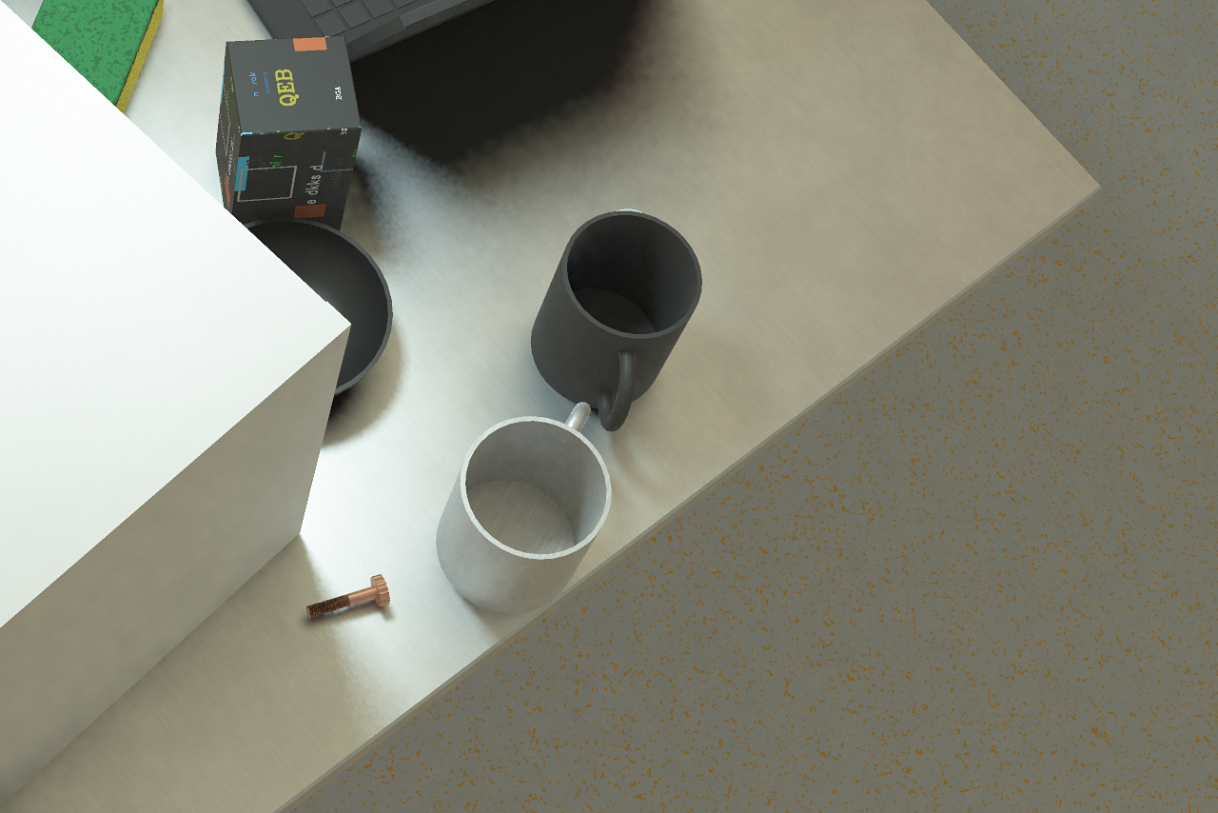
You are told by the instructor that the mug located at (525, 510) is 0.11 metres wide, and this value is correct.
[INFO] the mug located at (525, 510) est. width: 0.11 metres
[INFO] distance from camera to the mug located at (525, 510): 1.56 metres
